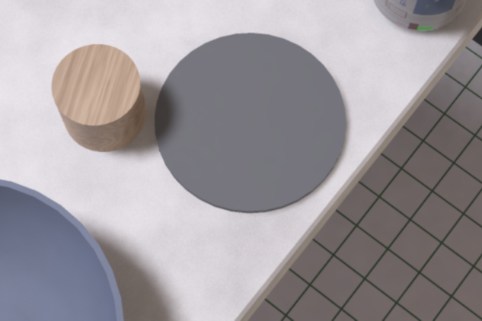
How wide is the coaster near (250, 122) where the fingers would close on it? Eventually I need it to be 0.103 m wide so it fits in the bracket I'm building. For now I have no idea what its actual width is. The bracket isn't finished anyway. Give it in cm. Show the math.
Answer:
Depth ~ 56.2 cm
Edge pixels: (154, 123), (345, 123)
Size in pixels = 345 - 154 = 191 px
Focal length ~ 1080 px
Real size = depth * size in pixels / focal length = 56.2 * 191 / 1080 = 9.9 cm
